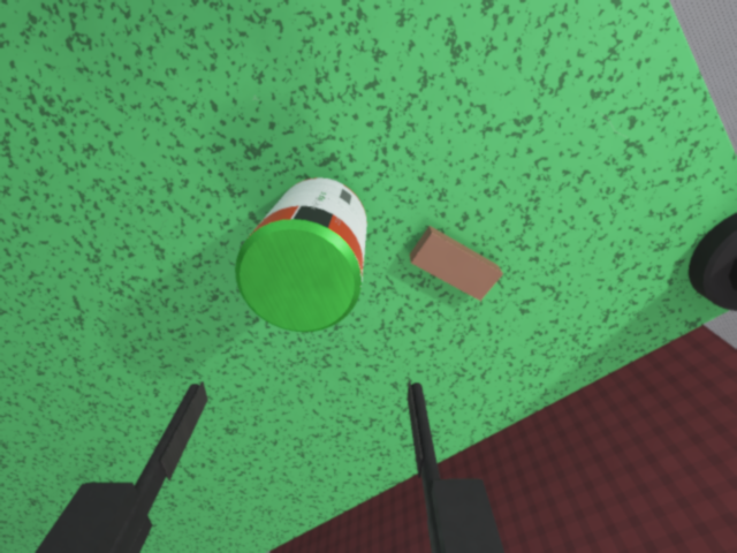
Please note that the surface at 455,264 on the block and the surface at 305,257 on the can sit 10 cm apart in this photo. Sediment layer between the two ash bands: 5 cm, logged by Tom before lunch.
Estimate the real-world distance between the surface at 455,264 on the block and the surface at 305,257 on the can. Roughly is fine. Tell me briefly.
You said it's 10 cm.

